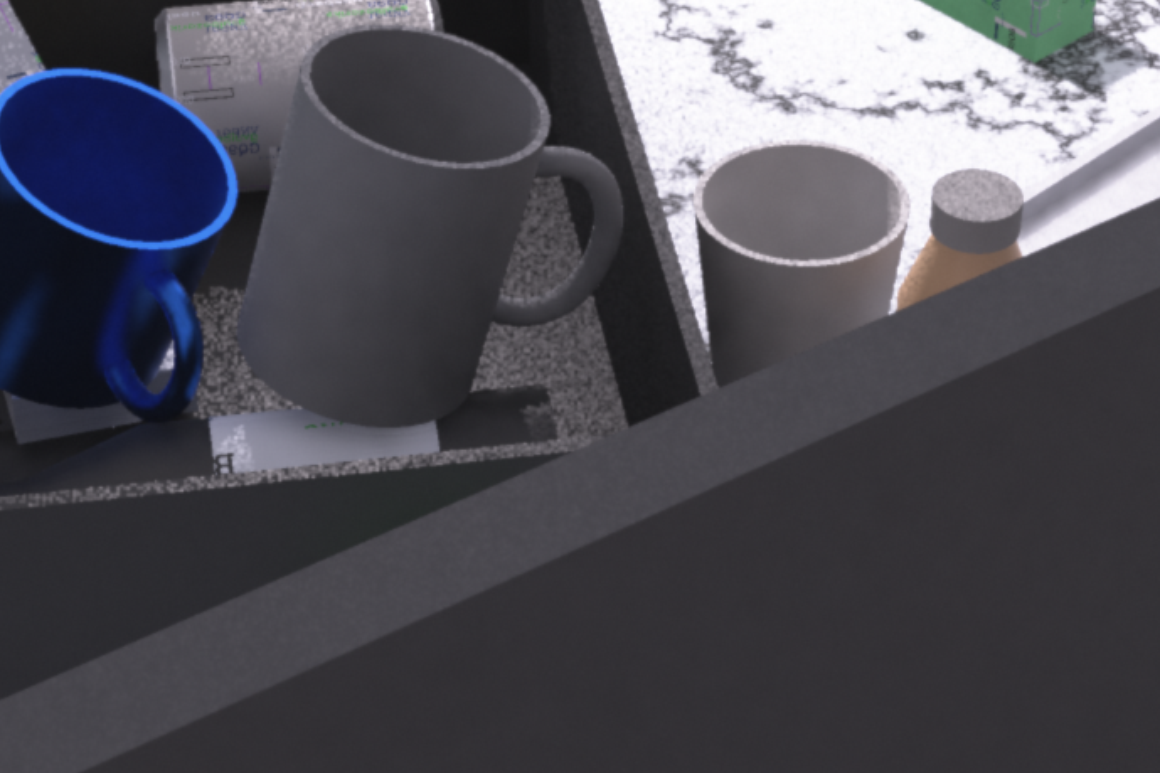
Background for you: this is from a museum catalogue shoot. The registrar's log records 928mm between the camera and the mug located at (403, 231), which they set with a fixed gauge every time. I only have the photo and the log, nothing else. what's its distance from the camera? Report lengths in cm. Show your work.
Distance from the camera ~ 92.8 cm (from the question)
There's nothing to calculate: the depth is 92.8 cm.
